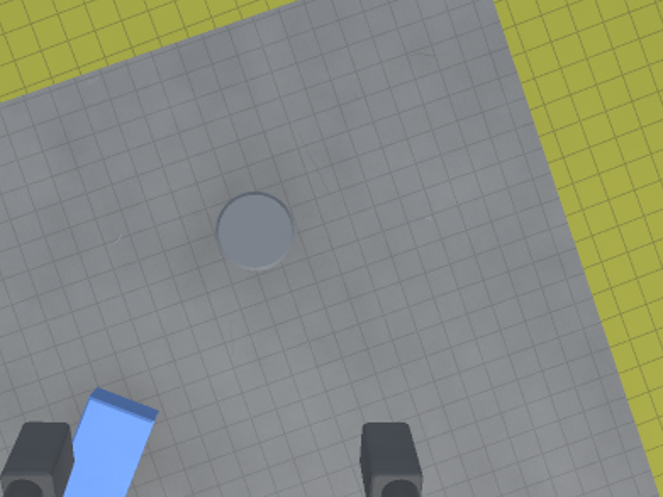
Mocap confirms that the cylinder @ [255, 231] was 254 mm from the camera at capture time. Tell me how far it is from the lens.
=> 254 mm
